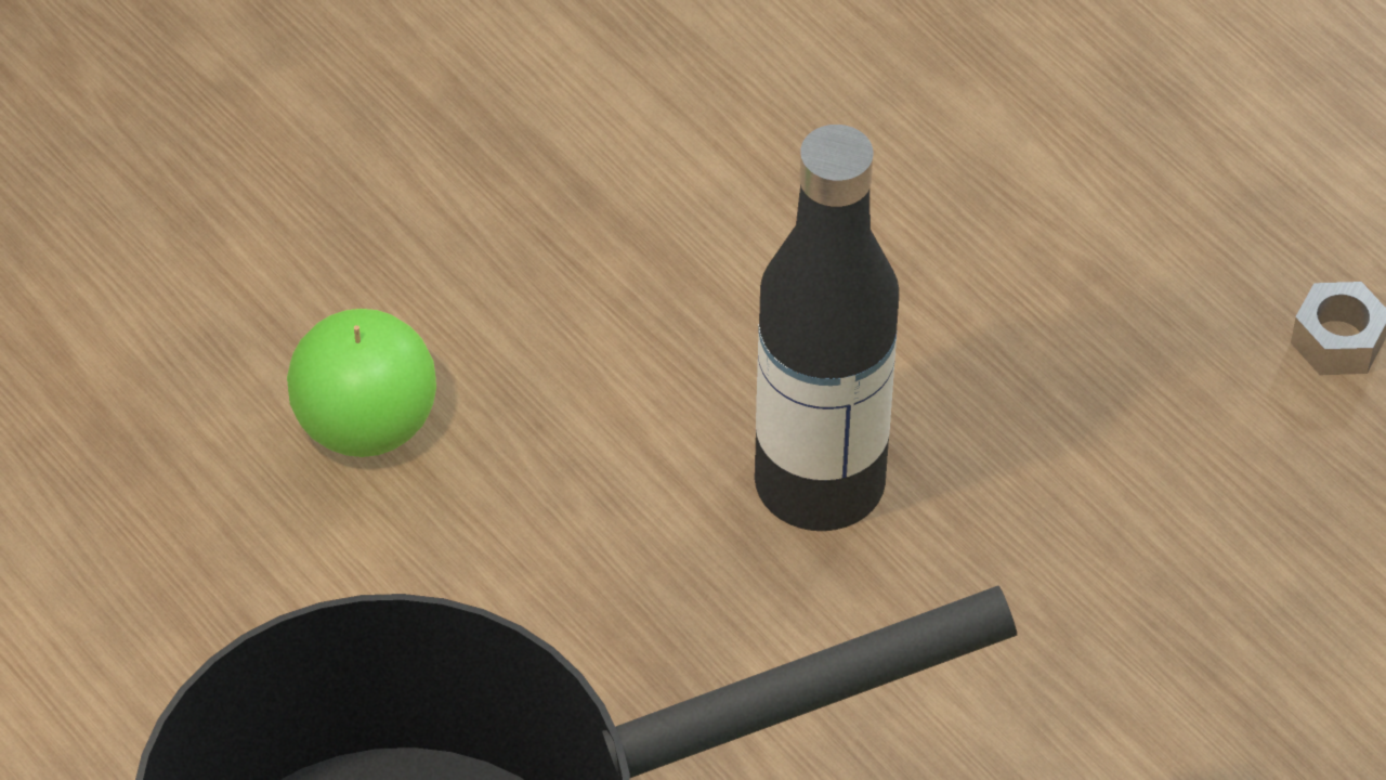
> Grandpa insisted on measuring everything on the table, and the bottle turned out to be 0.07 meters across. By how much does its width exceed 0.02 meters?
That comes to 0.05 meters.
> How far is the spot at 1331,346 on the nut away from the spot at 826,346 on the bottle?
Straight line: 0.34 meters.
